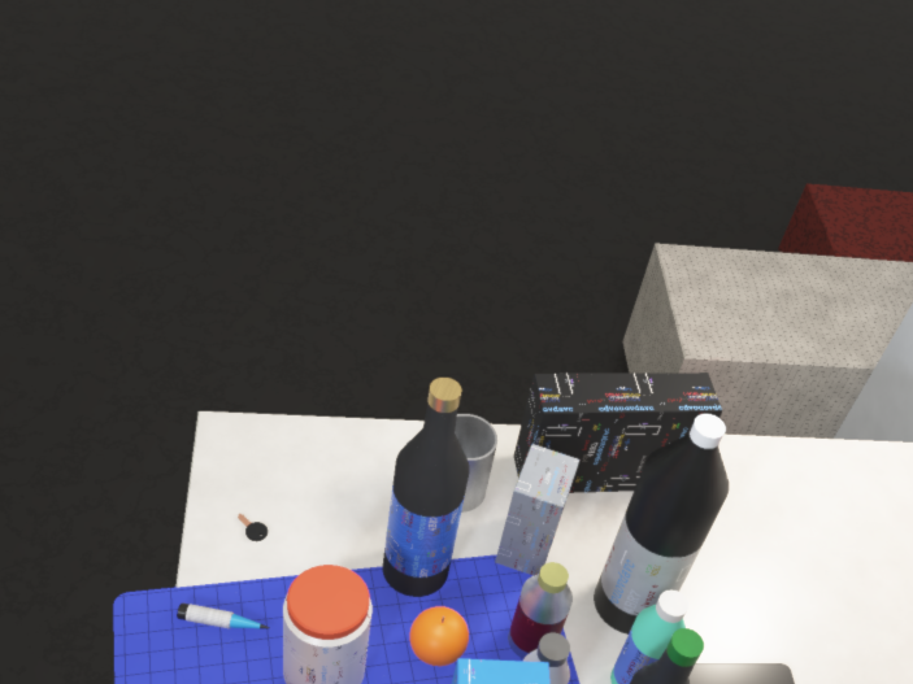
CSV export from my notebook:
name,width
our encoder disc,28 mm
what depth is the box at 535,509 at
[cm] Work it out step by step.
Actual span ~ 5.6 cm
Opposite edges: (511, 502), (560, 518)
Apparent span = sqrt((560 - 511)**2 + (518 - 502)**2) = 52 px
Focal length ~ 1100 px
Distance from the camera = focal length * actual span / apparent span = 1100 * 5.6 / 52 = 118.5 cm
